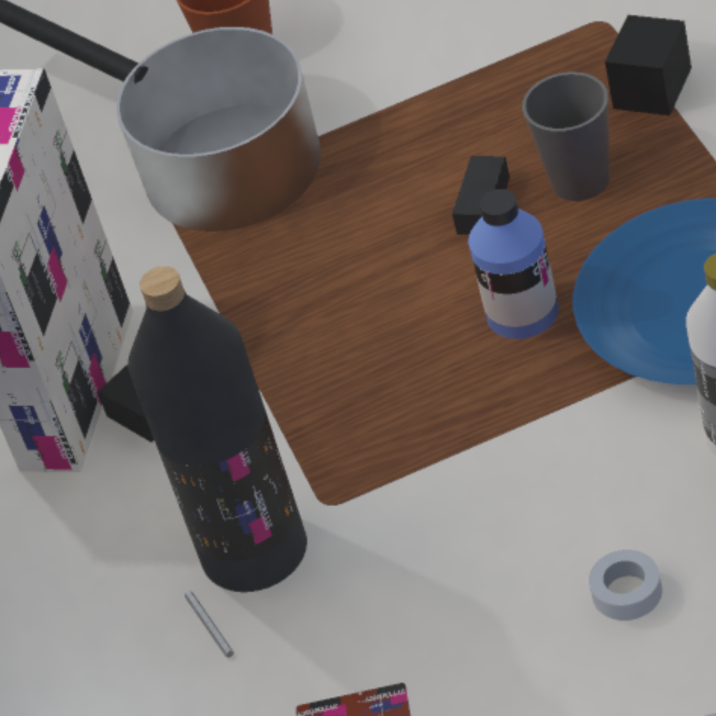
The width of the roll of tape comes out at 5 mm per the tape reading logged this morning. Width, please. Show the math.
5 mm can't be right, so I'll go by the picture.
Distance ≈ 218.2 cm
Edges: (589, 585), (660, 585)
Size in pixels = 660 - 589 = 71 px
Focal length ≈ 2880 px
Actual size = distance * size in pixels / focal length = 218.2 * 71 / 2880 = 5.4 cm
